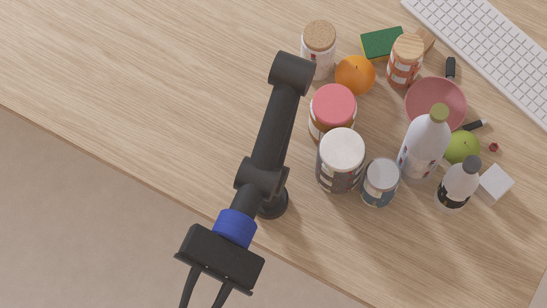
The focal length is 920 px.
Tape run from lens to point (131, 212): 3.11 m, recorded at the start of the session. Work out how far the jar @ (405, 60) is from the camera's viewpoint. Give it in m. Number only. 2.2
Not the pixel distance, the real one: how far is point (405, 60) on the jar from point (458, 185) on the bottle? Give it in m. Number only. 0.33
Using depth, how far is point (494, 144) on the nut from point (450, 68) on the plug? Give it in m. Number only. 0.23
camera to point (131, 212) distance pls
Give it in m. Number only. 3.11
